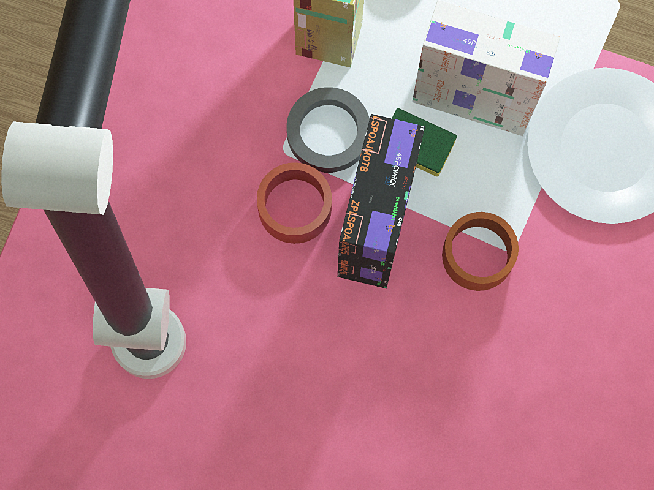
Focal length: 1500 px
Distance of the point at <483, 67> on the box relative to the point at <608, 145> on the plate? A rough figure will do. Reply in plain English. Somewhere around 27cm.
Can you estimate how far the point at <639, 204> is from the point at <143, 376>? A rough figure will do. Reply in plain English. Roughly 67cm in a straight line.
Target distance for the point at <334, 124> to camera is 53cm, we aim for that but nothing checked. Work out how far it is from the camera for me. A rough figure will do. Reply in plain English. Depth: 197cm.
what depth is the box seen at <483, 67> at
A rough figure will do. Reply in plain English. Estimated at 178cm.
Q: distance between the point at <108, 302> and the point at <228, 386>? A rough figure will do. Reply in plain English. Close to 38cm.
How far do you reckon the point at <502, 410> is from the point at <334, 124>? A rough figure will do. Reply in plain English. Approximately 43cm.
